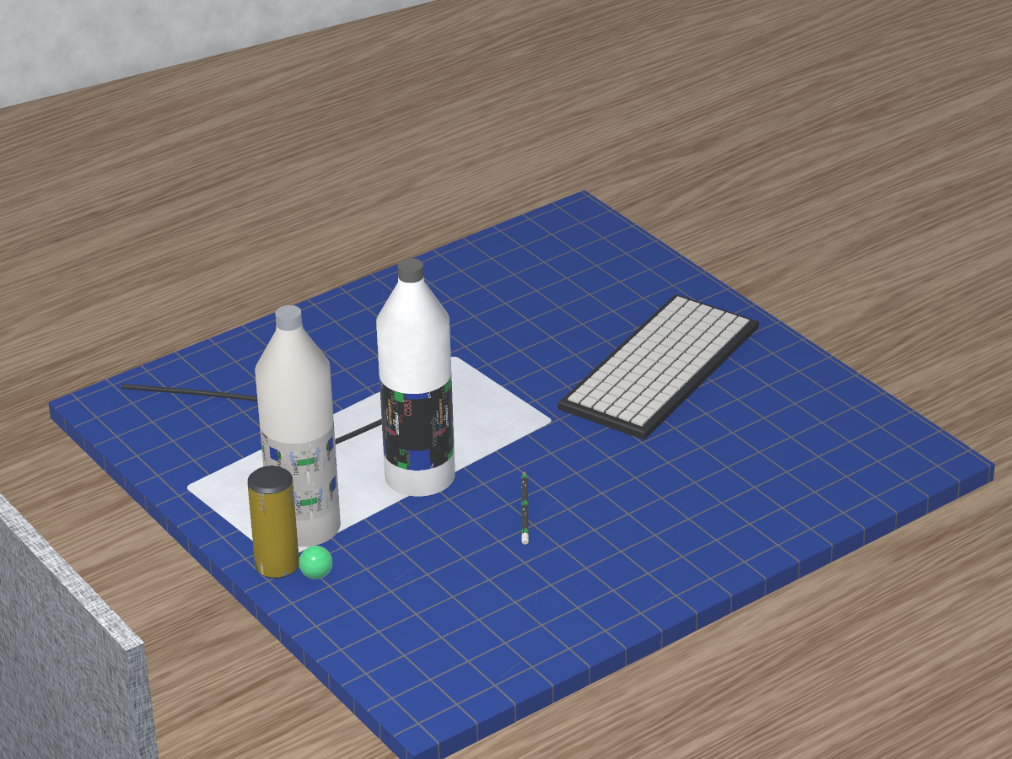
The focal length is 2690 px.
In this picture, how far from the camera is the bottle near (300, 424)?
around 3.15 meters
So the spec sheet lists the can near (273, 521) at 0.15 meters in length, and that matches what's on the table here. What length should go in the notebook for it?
0.15 meters
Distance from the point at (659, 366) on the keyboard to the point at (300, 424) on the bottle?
around 0.62 meters
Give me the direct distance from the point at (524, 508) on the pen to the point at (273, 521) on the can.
around 0.35 meters
